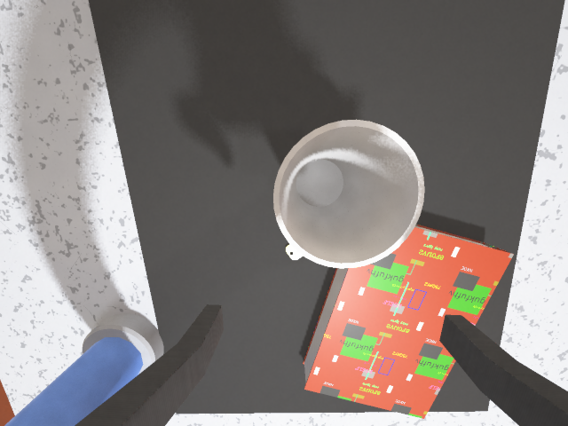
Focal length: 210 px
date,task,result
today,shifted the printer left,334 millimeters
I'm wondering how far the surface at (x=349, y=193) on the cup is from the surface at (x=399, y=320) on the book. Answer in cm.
14.1
